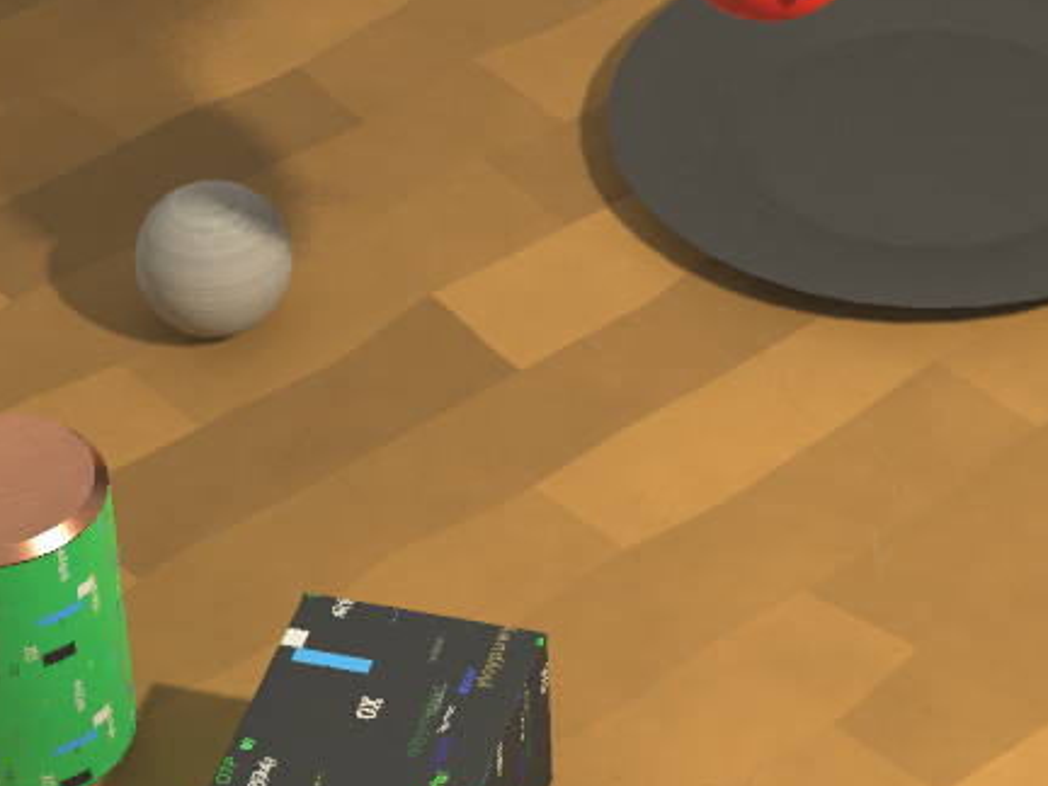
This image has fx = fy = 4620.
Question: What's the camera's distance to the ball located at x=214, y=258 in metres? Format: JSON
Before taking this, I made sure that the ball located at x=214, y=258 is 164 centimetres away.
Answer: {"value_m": 1.64}

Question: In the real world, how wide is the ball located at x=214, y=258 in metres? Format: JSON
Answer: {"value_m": 0.06}

